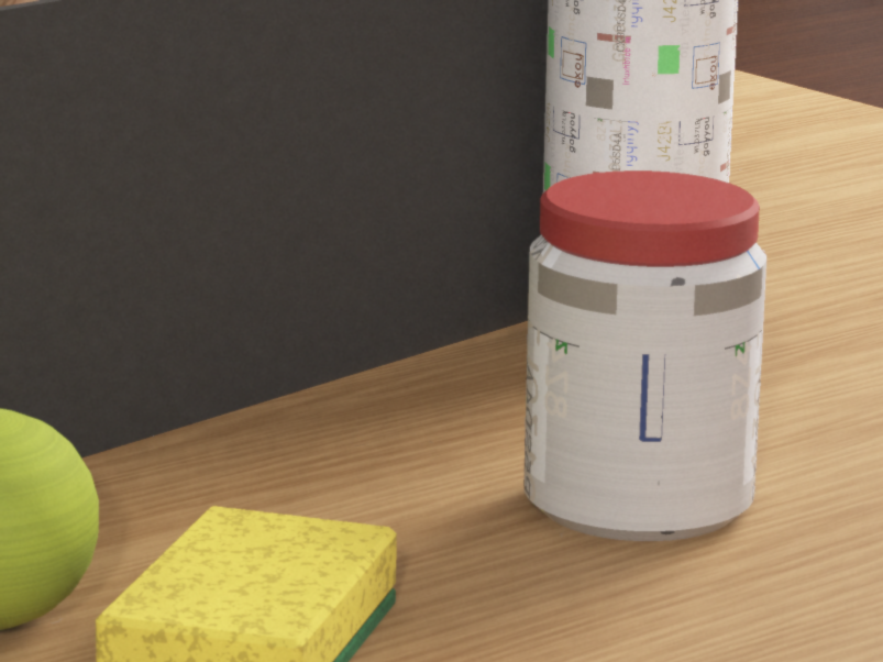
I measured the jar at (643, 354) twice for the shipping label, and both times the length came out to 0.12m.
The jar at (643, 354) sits 0.937m from the camera.
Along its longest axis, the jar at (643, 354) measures 0.12m.
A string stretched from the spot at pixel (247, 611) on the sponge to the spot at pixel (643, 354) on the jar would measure 0.166m.
